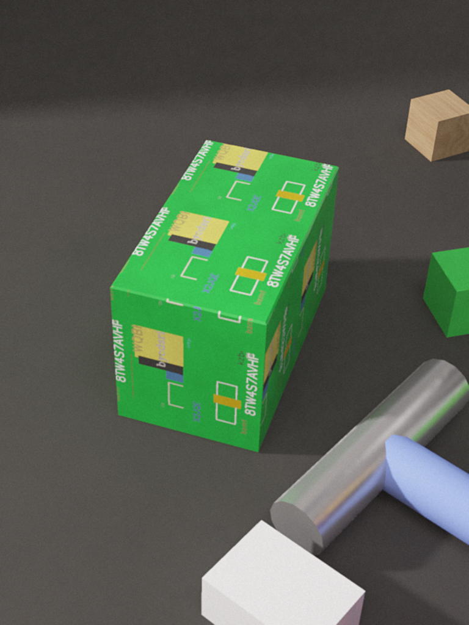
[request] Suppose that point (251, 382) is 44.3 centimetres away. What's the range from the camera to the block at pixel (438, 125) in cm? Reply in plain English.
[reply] Depth: 63.4 centimetres.
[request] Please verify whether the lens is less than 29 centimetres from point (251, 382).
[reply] no
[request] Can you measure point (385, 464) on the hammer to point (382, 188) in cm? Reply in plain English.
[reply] Straight line: 23.4 centimetres.
